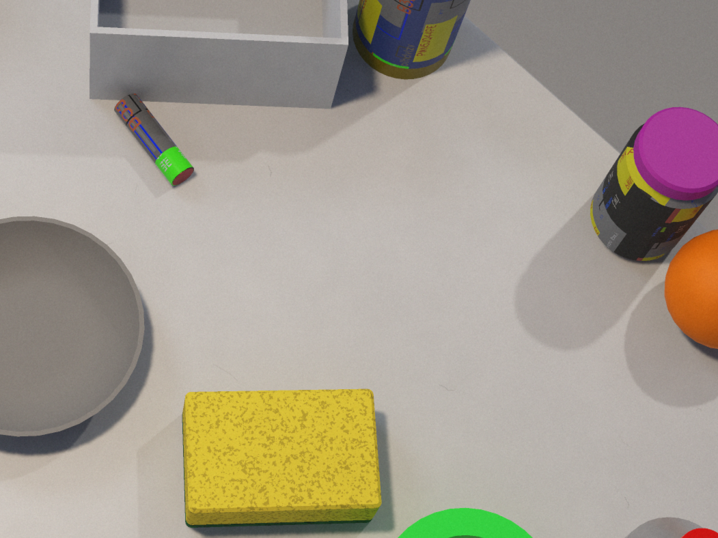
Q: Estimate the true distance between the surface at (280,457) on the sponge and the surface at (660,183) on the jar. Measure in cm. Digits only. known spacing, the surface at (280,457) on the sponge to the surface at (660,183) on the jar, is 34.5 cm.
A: 34.5
